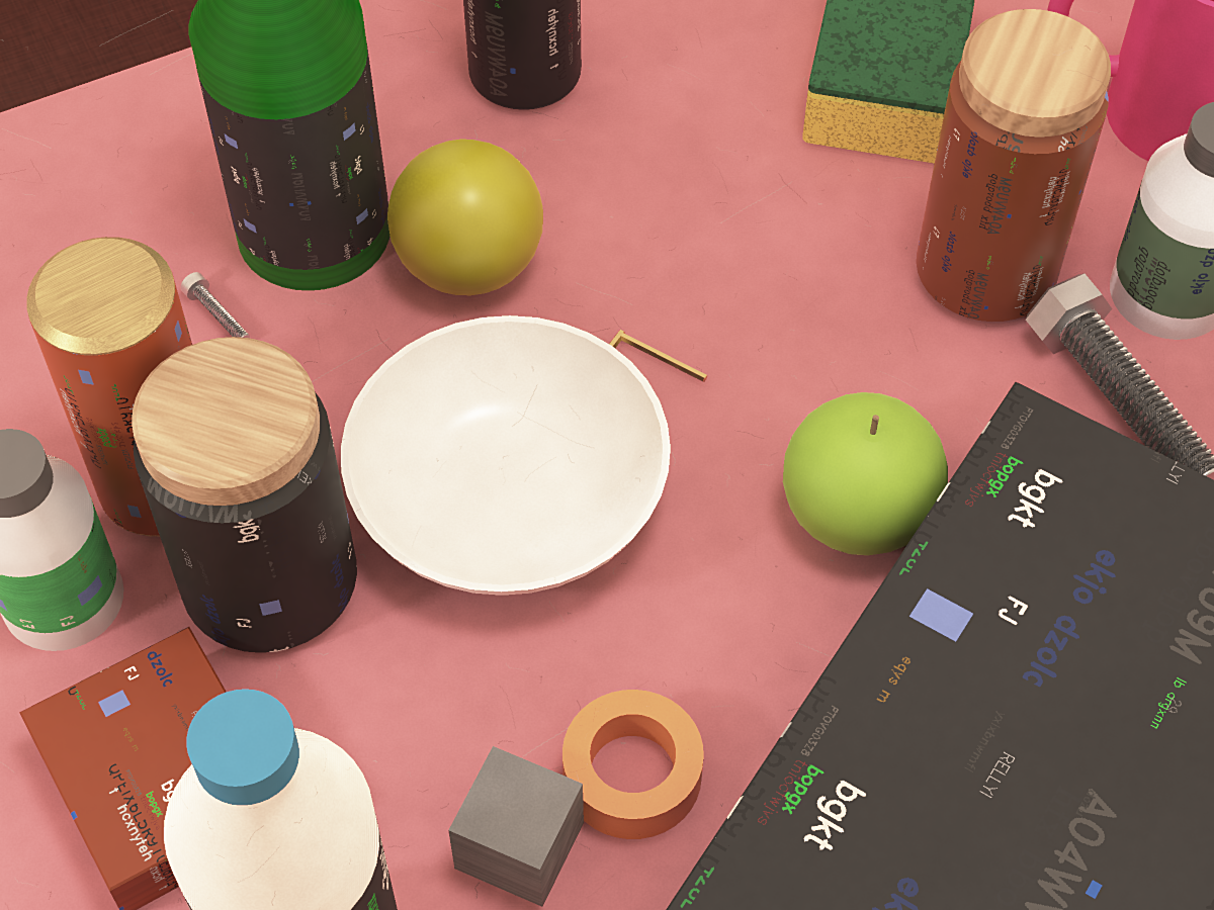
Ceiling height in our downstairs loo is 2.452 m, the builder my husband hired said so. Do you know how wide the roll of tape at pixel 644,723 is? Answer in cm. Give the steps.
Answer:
Depth ≈ 77.6 cm
Edges: (562, 764), (702, 764)
Apparent span = 702 − 562 = 140 px
Focal length ≈ 2100 px
Real span = depth × apparent span ÷ focal length = 77.6 × 140 ÷ 2100 = 5.2 cm
